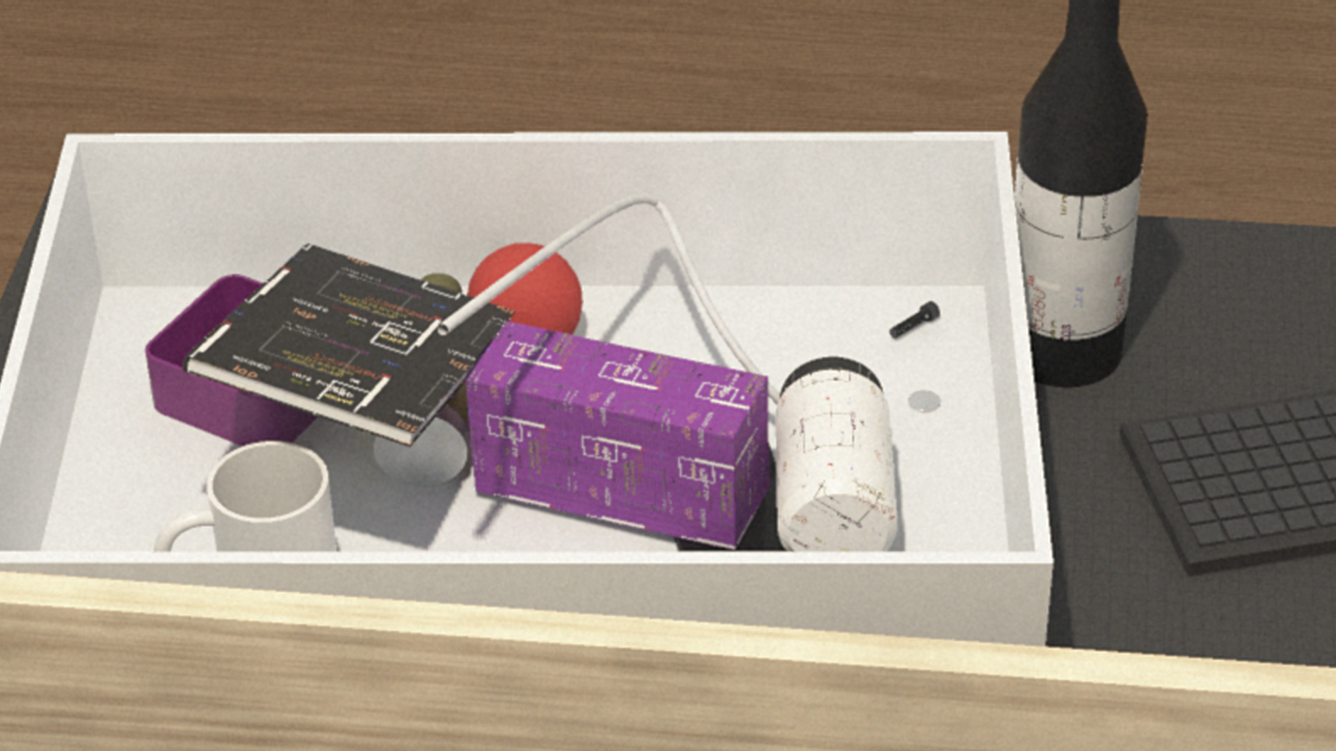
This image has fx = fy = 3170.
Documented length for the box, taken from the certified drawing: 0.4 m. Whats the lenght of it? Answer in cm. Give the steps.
Physical size ≈ 40.0 cm (as stated)
Answer: 40.0 cm
